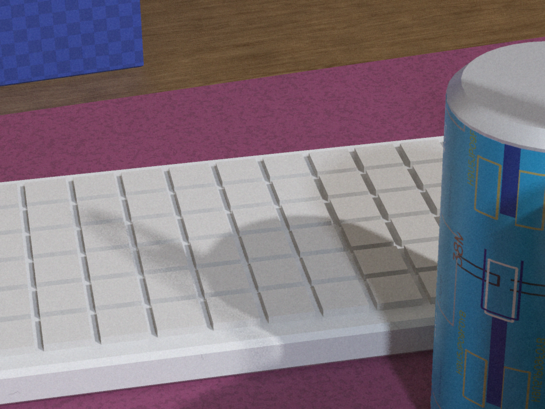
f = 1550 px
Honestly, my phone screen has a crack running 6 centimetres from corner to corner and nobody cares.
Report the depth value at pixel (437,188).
Around 60 centimetres.
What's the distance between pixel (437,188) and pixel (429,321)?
Around 8 centimetres.
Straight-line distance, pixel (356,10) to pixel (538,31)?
Around 32 centimetres.
